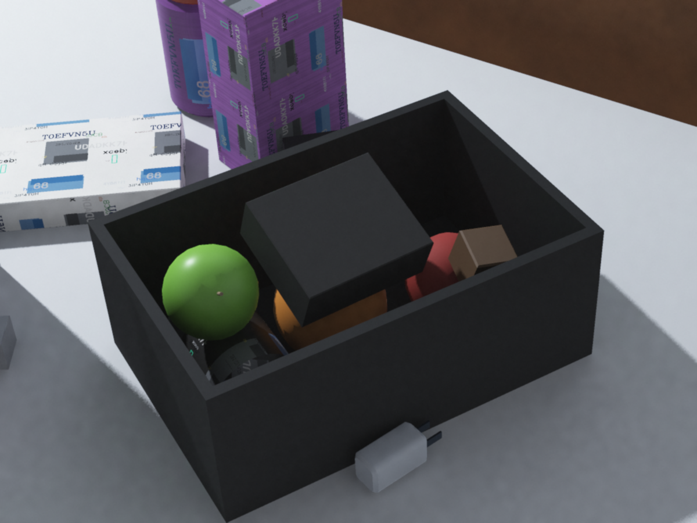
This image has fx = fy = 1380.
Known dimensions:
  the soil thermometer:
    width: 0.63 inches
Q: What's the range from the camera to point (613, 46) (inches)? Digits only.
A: 52
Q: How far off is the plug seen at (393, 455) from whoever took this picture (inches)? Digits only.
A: 36
